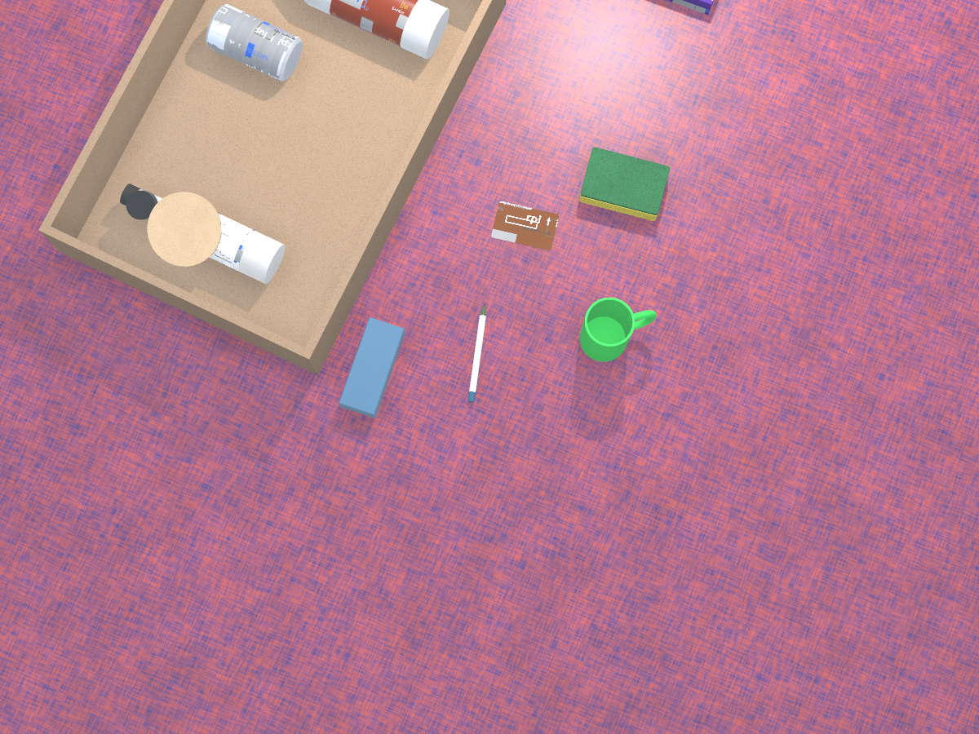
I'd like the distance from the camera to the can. about 2.31 m
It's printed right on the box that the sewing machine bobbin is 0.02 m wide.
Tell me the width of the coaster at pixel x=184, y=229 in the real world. about 0.1 m
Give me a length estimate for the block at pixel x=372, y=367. about 0.13 m
